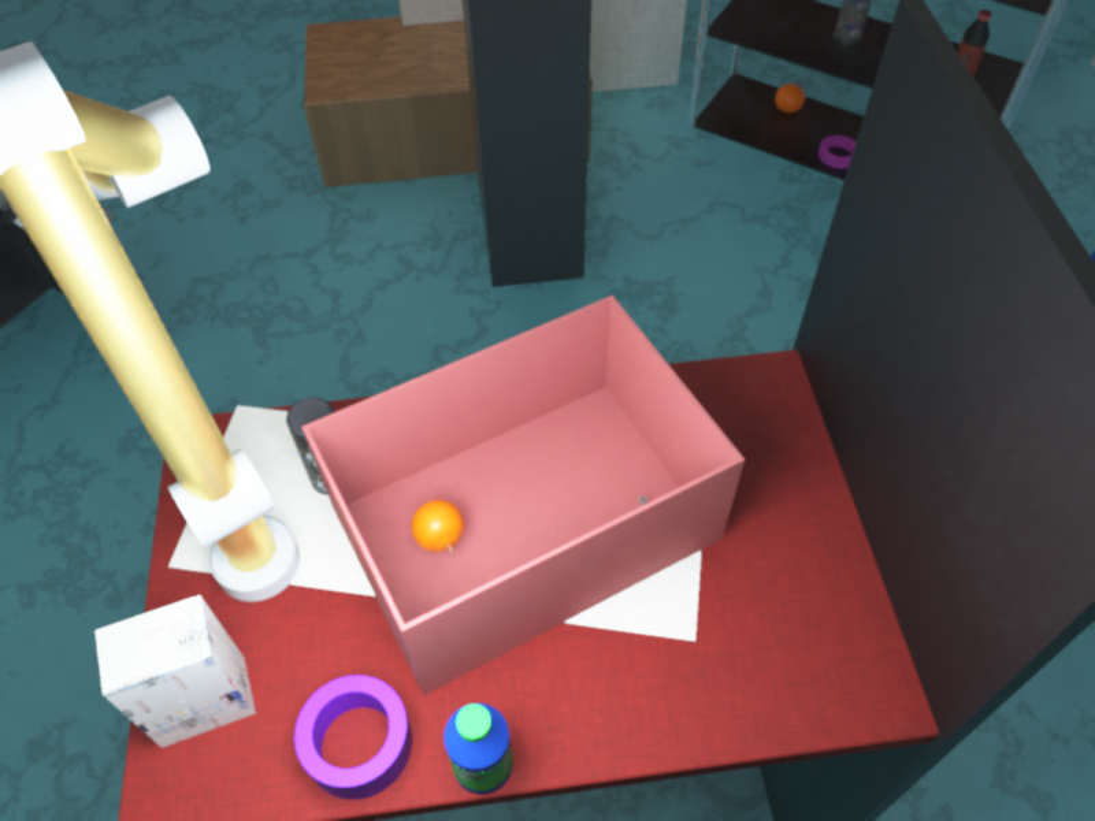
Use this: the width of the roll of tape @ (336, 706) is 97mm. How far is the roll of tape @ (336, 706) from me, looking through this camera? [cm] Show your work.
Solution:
Actual size ≈ 9.7 cm (given)
Endpoints: (303, 763), (403, 713)
Size in the image = sqrt((403 - 303)^2 + (763 - 713)^2) = 112 px
Focal length ≈ 960 px
Distance = focal length * actual size / size in the image = 960 * 9.7 / 112 = 83.1 cm
